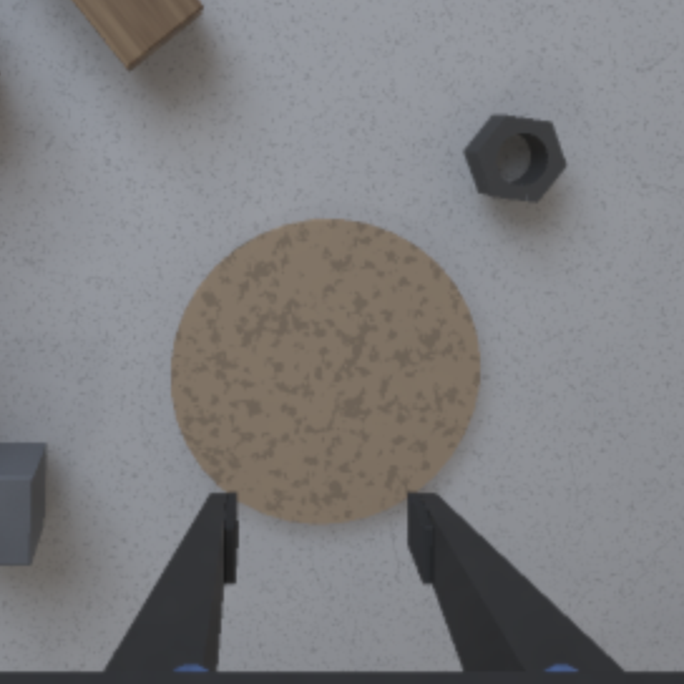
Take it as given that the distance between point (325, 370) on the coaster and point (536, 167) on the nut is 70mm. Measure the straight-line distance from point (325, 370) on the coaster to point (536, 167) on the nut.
70mm

